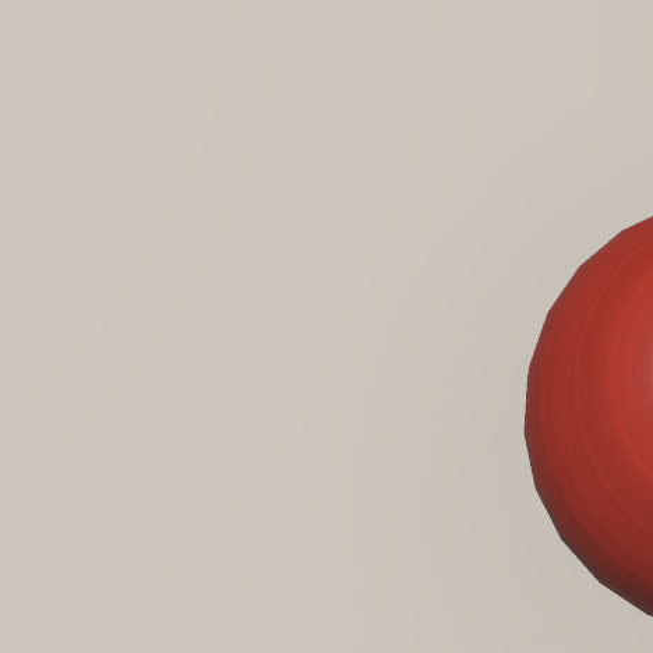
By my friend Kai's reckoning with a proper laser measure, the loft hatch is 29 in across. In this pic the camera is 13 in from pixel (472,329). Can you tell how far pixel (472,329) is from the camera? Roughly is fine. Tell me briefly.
That's 13 in.
